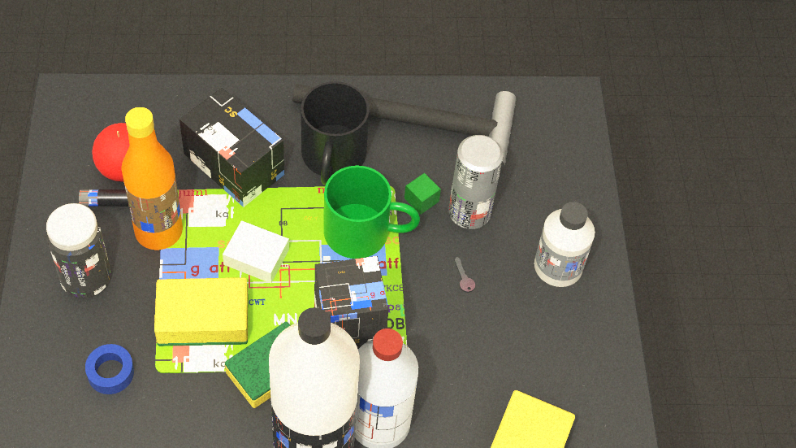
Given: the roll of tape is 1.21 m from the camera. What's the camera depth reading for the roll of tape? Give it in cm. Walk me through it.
Depth ≈ 121.0 cm (as stated)
There's nothing to calculate: the depth is 121.0 cm.
